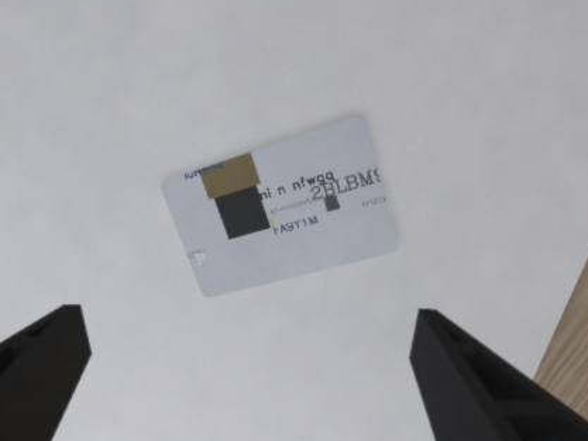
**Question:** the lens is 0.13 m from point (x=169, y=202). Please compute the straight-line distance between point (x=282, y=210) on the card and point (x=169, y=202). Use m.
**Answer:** 0.035 m.

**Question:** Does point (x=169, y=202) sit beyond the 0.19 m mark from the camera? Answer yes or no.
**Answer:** No.

